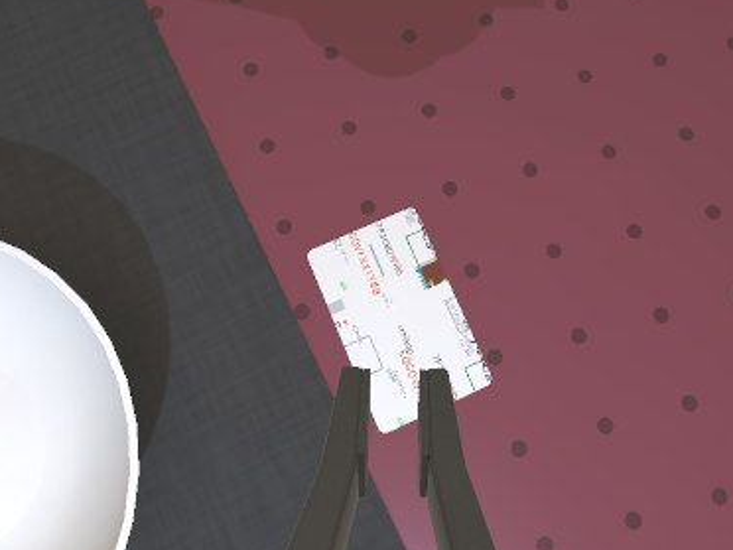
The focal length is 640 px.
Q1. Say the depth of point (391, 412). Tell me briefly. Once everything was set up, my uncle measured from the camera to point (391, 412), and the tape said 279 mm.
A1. That's given as 279 mm.

